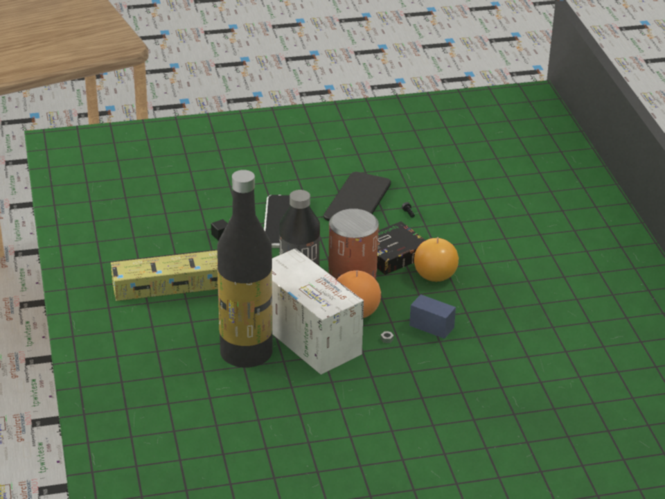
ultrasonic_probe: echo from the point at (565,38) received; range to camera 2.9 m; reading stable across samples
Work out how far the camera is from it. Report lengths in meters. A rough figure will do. The answer is 2.9 m.
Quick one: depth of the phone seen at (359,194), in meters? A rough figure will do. Depth: 2.7 m.
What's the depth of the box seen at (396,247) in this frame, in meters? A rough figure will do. It's 2.5 m away.
